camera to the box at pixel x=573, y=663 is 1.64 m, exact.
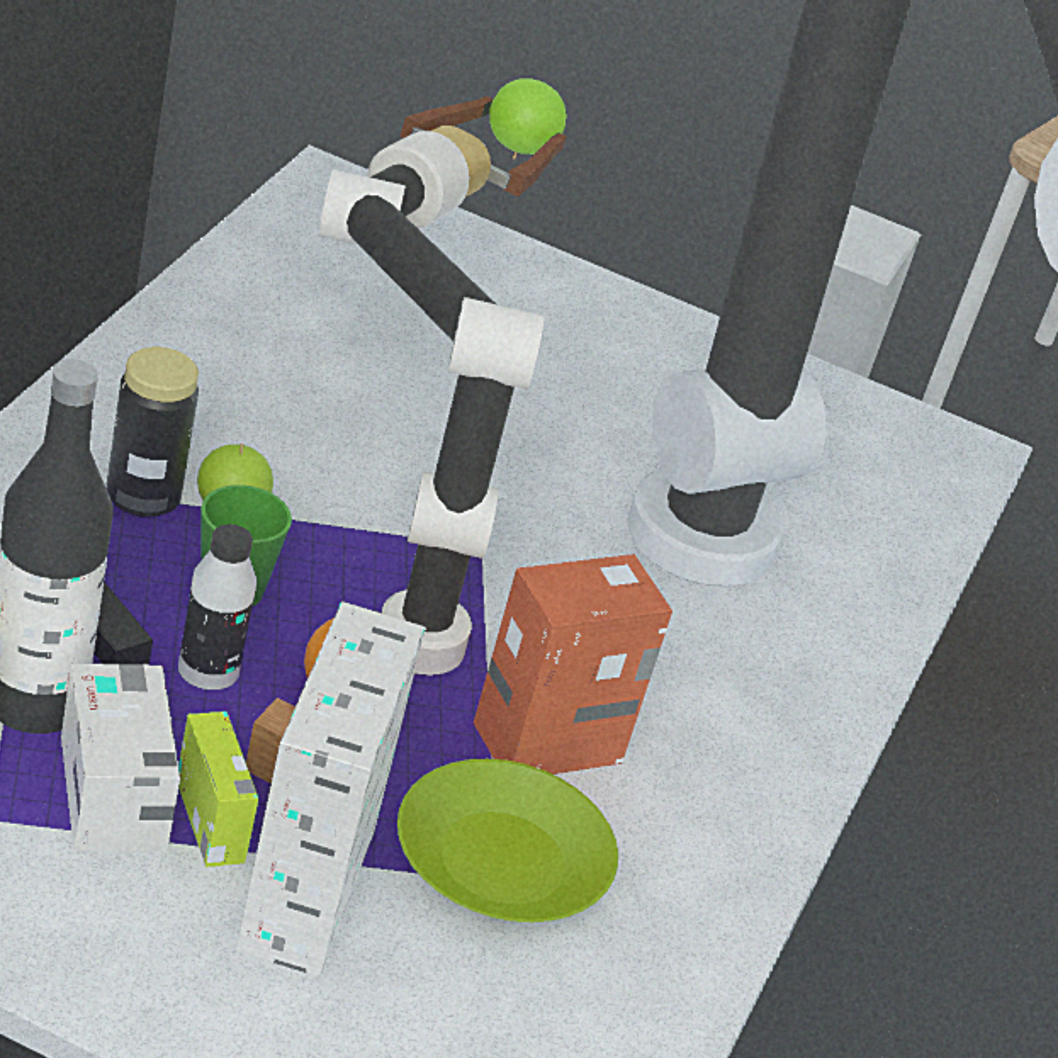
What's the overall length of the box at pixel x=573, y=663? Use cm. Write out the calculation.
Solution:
Depth ≈ 164.0 cm, as given
Endpoints: (544, 770), (603, 557)
Size in the image = √((603 − 544)² + (770 − 557)²) = 221 px
Focal length ≈ 2570 px
Physical size = depth × size in the image ÷ focal length = 164.0 × 221 ÷ 2570 = 14.1 cm
